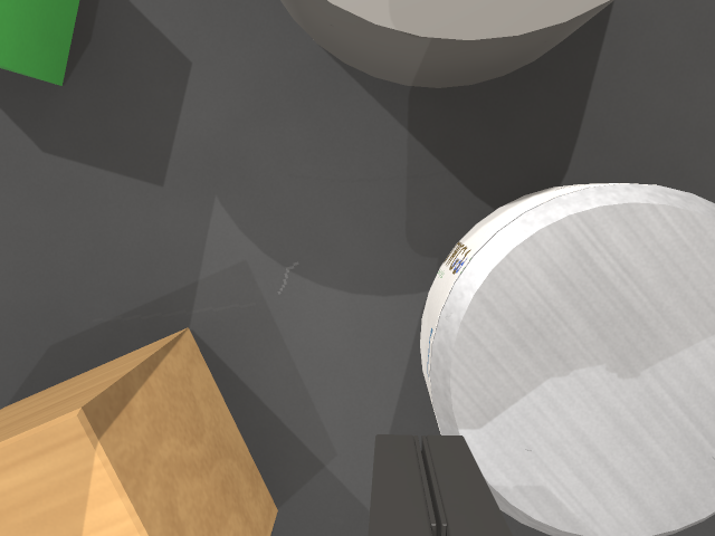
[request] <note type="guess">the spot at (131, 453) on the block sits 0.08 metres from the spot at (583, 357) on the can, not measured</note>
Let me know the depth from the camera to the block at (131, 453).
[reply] 0.109 metres
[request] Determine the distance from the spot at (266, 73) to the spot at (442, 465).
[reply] 0.11 metres
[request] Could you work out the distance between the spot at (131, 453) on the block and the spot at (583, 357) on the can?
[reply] 0.096 metres
